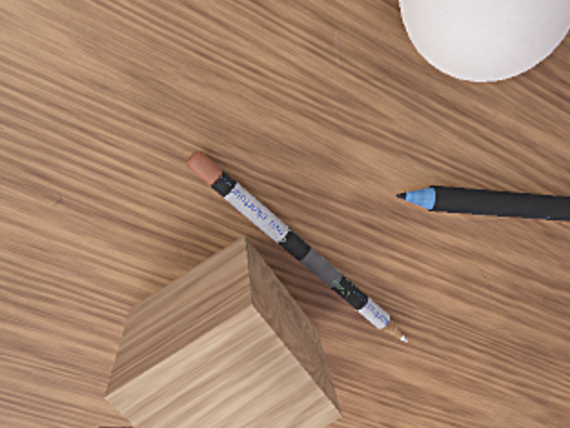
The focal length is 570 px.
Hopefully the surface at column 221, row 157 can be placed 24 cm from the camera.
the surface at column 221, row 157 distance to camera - 20.4 cm.
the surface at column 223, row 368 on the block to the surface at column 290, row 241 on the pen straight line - 5.7 cm.
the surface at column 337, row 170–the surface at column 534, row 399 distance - 15.4 cm.
